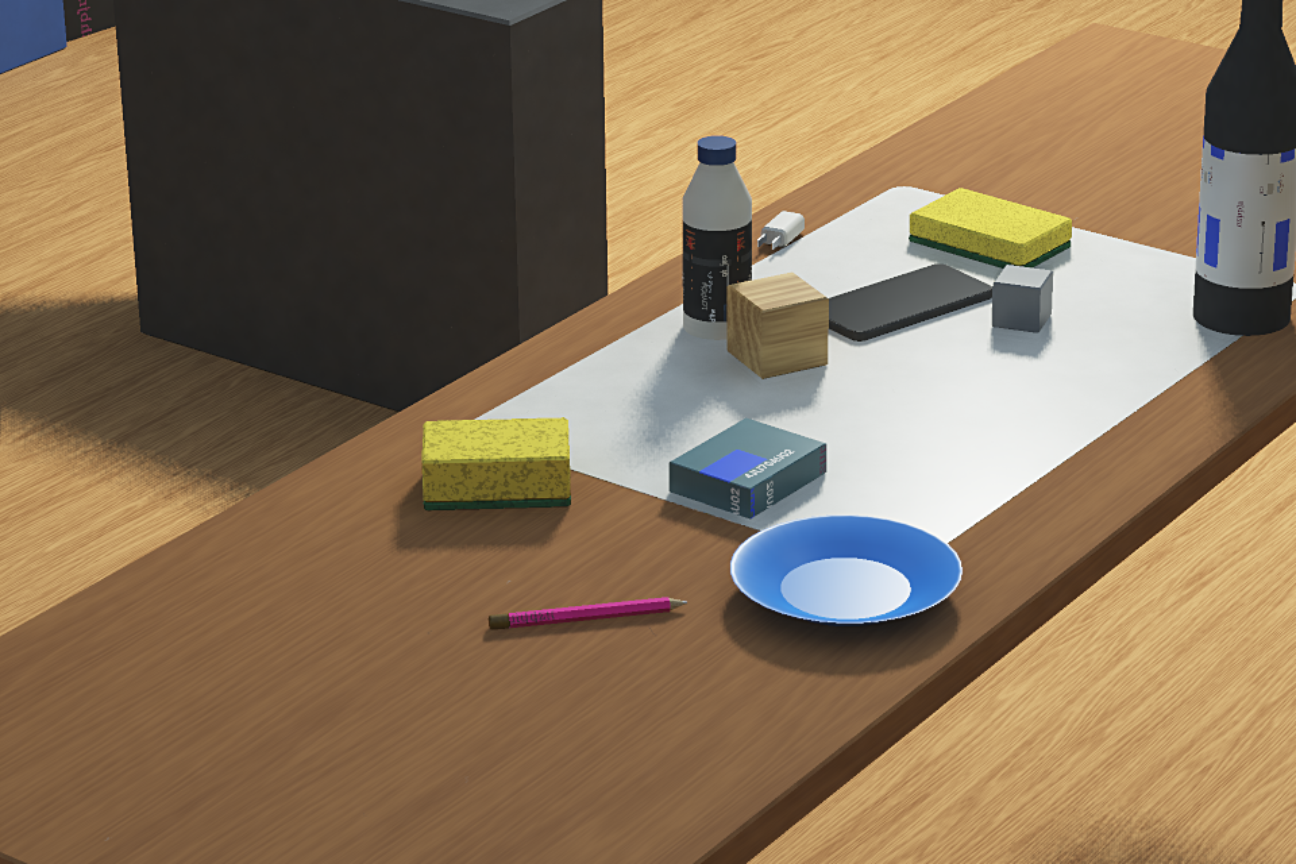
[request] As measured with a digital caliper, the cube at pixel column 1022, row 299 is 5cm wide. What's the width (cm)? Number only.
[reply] 5
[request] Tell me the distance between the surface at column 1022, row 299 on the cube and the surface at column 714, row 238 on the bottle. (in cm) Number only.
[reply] 27
